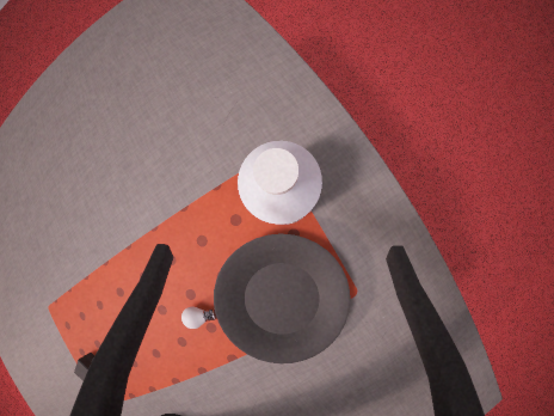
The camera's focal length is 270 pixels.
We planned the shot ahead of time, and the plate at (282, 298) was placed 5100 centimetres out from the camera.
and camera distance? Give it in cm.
Roughly 31.7 centimetres. The 5100 centimetres figure must have the wrong number or unit.
